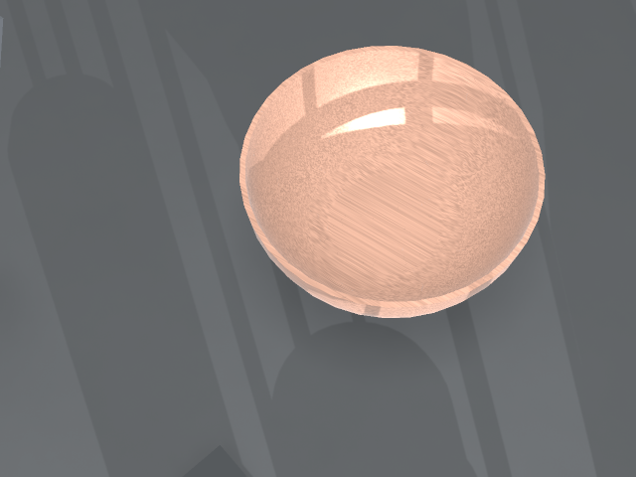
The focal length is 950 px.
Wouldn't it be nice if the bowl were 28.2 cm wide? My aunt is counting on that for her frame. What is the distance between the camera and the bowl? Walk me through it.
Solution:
Physical span ≈ 15.8 cm
Endpoints: (255, 234), (529, 125)
Span in pixels = √((529 - 255)² + (234 - 125)²) = 295 px
Depth = focal length × physical span / span in pixels = 950 × 15.8 / 295 = 50.9 cm
